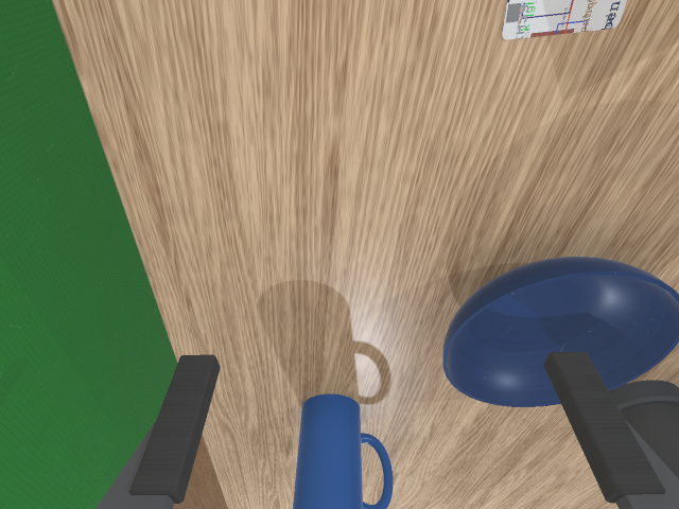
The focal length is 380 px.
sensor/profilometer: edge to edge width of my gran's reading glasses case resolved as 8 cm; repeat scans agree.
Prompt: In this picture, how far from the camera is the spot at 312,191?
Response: 24.4 cm

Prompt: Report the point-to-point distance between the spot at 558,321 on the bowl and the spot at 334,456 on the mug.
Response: 23.5 cm

